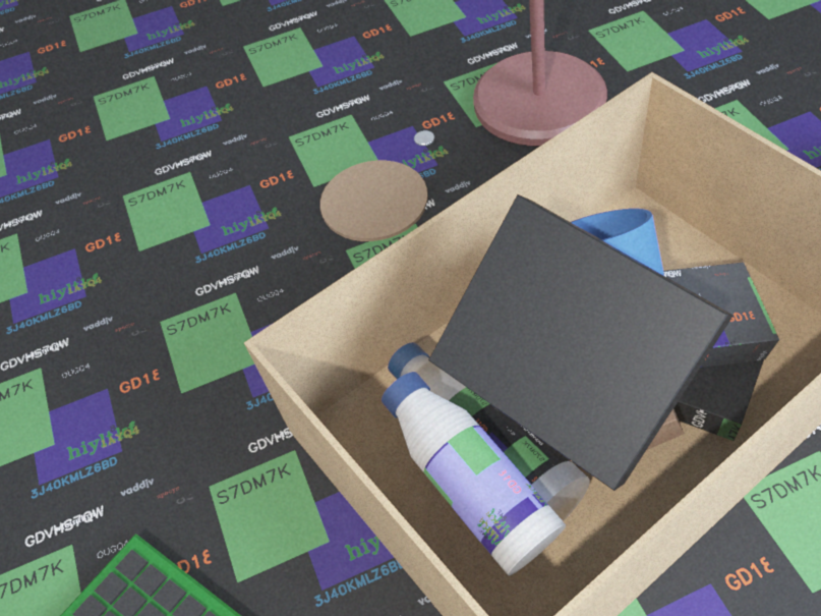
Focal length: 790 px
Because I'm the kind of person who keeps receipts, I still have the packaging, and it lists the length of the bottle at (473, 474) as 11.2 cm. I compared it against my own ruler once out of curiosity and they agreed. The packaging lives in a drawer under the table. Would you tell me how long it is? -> 11.2 cm
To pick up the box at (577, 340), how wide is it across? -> 11.6 cm
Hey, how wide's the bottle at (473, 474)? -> 3.5 cm
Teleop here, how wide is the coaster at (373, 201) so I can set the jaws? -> 8.1 cm
